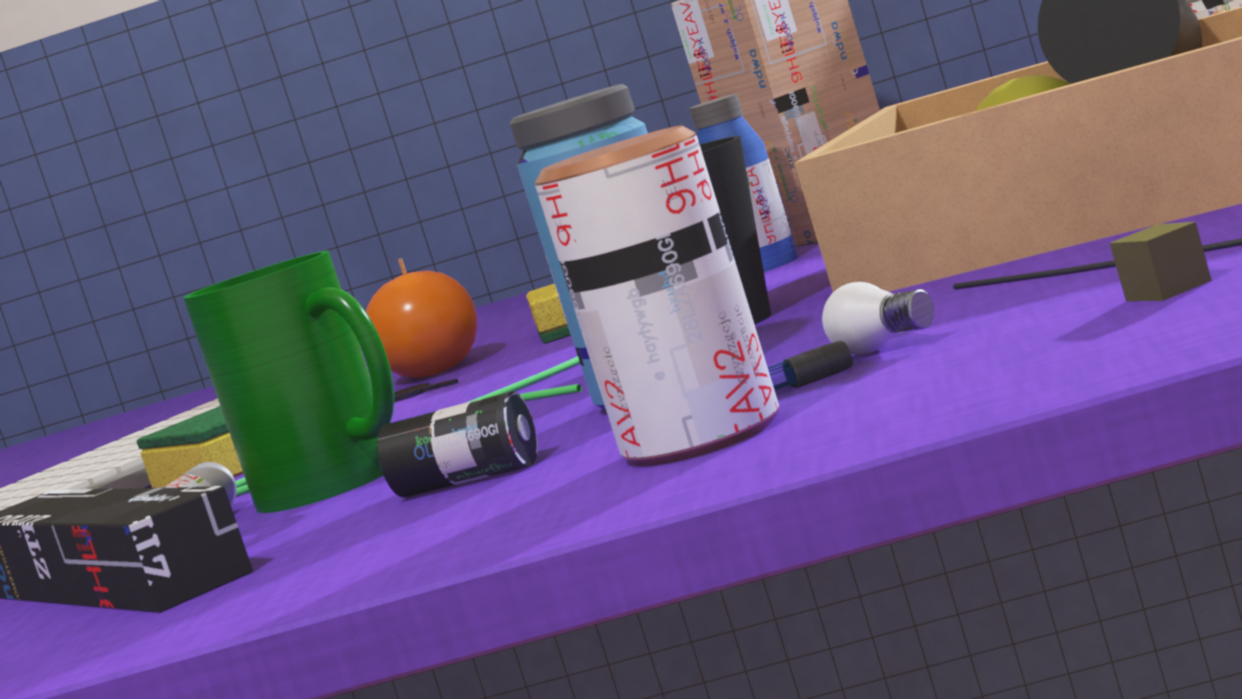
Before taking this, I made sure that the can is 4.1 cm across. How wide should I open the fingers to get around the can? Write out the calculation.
Actual size = 4.1 cm (as stated)
So the width is 4.1 cm.
